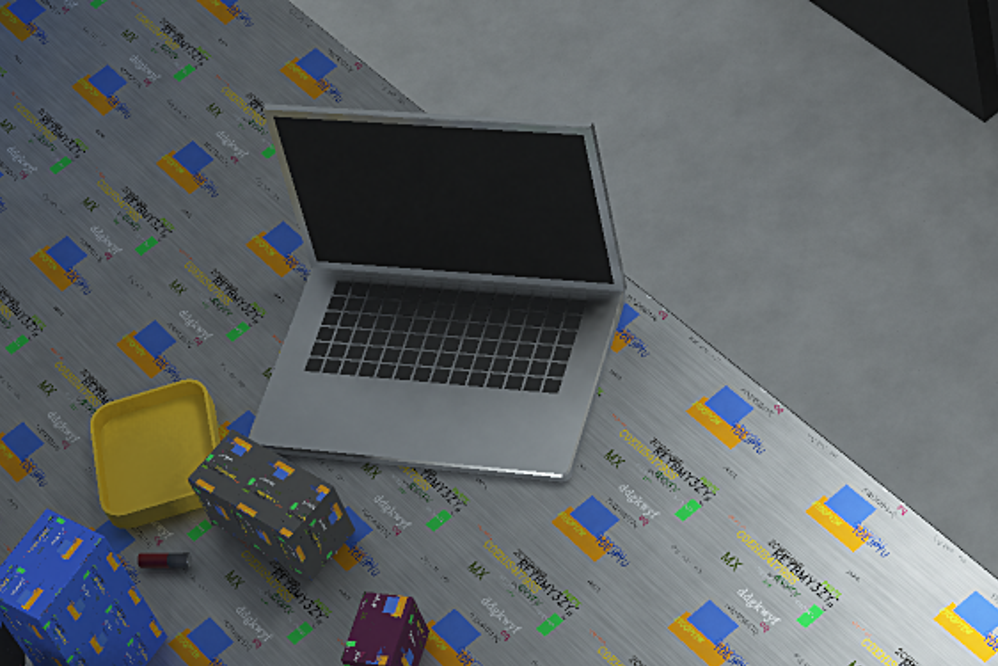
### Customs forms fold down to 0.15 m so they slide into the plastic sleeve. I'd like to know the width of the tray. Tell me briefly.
I'd say 0.13 m.

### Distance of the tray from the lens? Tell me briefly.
About 2.82 m from the camera.

